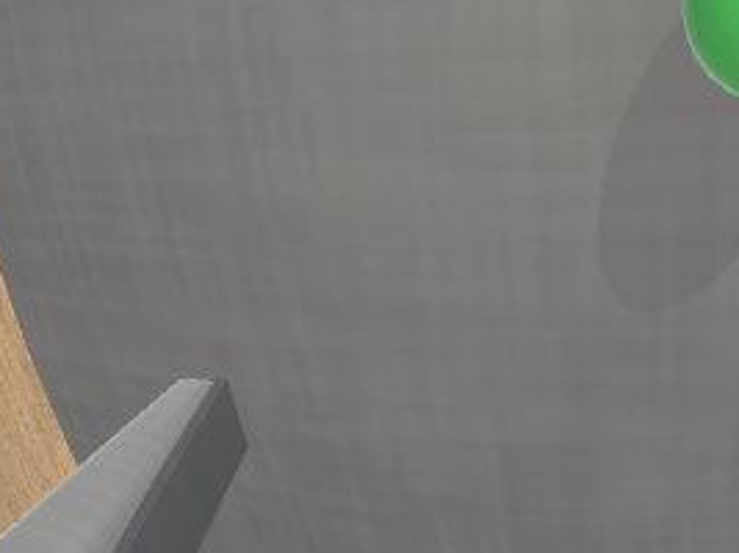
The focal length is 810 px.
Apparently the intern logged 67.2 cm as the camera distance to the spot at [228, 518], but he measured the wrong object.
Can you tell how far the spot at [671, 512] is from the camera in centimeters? 18
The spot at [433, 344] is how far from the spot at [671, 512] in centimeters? 7.1
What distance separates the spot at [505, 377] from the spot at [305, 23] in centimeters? 8.5
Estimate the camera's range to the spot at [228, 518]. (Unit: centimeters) 23
